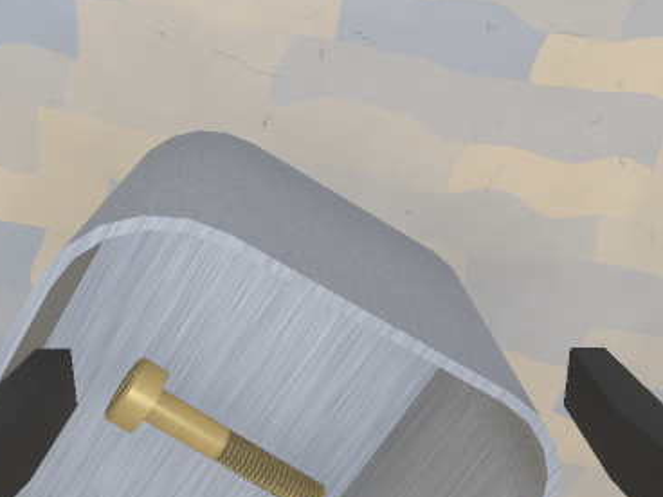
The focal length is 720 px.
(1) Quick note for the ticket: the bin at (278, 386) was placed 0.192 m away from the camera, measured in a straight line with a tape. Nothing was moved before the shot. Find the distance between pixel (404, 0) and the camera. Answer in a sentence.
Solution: The depth of pixel (404, 0) is 0.163 m.
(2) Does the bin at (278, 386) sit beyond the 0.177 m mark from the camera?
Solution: yes
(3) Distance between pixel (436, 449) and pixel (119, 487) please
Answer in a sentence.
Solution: In the real scene, pixel (436, 449) and pixel (119, 487) are separated by 0.091 m, point to point.
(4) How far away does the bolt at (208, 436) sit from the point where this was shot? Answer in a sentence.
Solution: The depth at the bolt at (208, 436) is 0.181 m.
